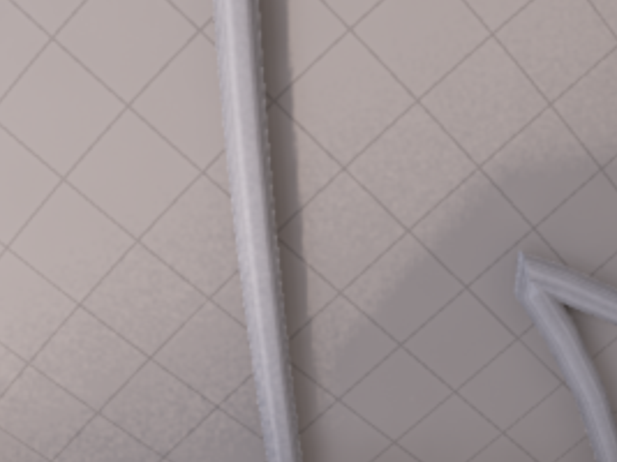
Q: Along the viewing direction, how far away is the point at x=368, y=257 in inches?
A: about 5.5 inches
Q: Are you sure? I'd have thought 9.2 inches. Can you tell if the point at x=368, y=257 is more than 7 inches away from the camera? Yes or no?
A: no
